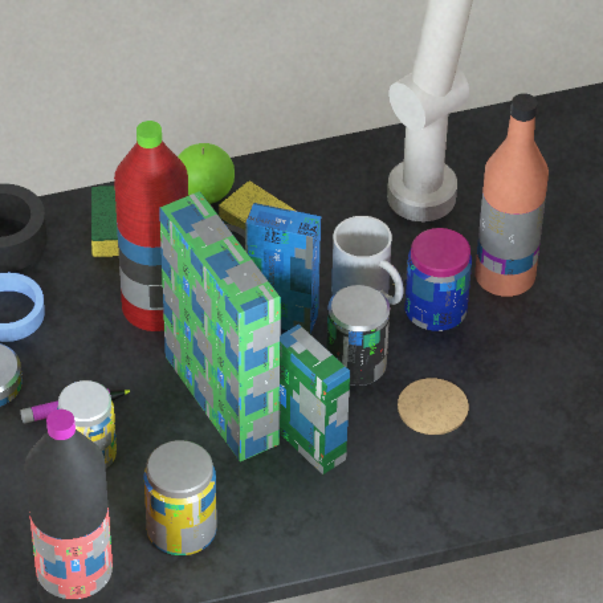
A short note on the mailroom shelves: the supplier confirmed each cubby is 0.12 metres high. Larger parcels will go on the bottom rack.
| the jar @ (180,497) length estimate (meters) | 0.14 |
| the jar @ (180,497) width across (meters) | 0.08 |
